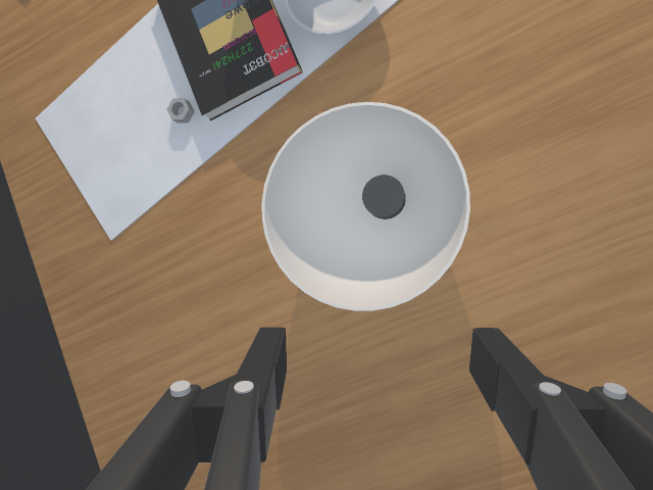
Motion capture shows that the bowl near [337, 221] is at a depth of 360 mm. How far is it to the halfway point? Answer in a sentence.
It works out to 180 mm.
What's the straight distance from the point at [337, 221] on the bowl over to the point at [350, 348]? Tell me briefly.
Straight line: 105 mm.
